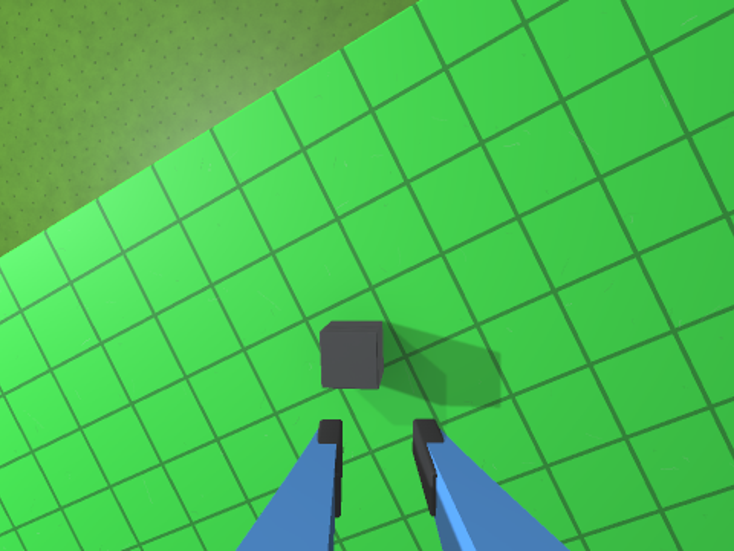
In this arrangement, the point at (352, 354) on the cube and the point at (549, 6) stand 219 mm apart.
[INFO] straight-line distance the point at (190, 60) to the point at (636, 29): 1235 mm
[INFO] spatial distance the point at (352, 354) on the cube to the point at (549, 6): 219 mm
